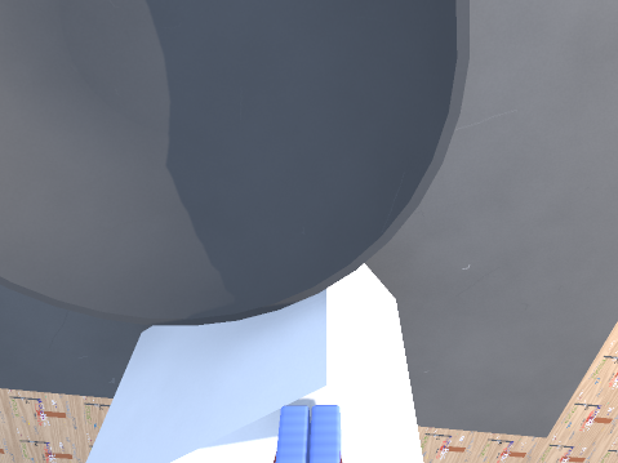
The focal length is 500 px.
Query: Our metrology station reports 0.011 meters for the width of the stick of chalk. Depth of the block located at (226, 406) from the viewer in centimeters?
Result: 15.4 centimeters
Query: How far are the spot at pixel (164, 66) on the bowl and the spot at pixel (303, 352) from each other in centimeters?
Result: 9.8 centimeters
